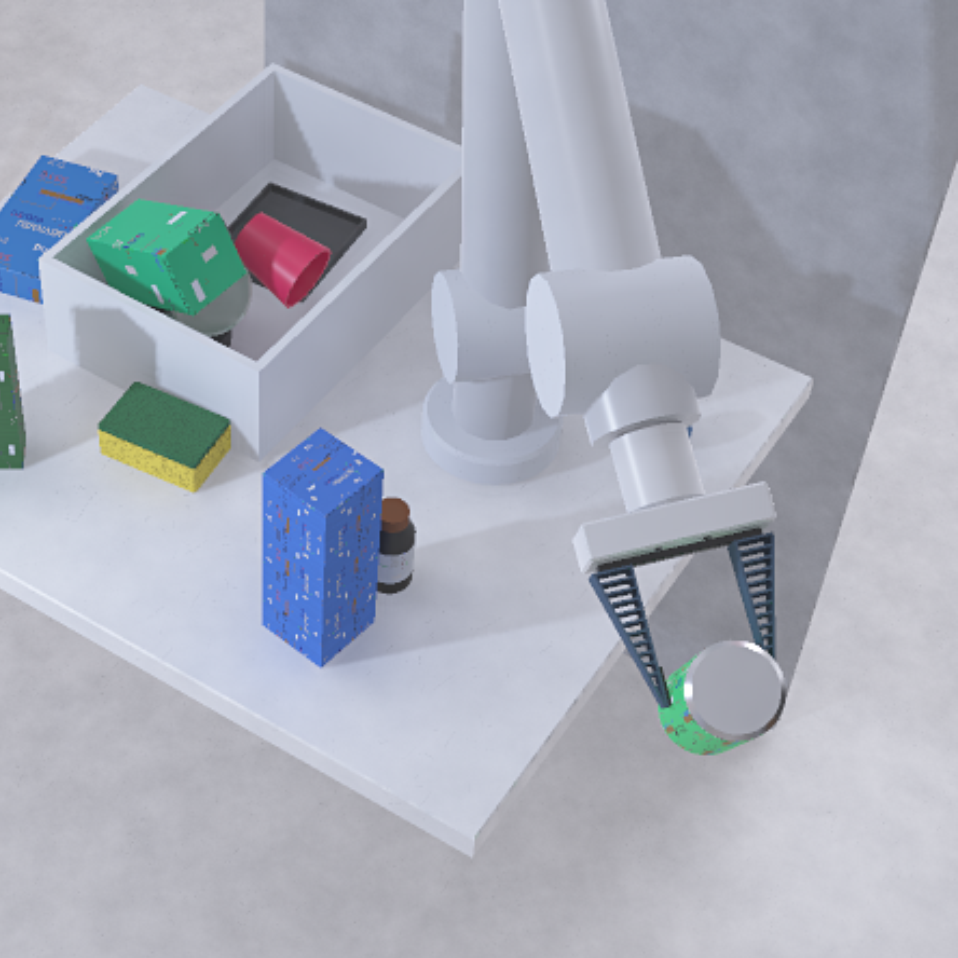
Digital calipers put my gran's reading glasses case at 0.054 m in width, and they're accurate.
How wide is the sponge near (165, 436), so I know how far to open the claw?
Around 0.08 m across.

